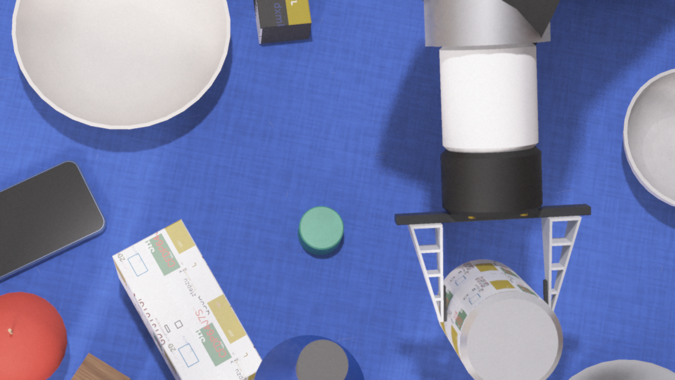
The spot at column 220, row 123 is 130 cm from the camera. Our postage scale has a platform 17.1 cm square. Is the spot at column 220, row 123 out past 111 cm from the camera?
yes

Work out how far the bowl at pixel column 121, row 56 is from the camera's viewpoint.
The camera is 130.5 cm from the bowl at pixel column 121, row 56.

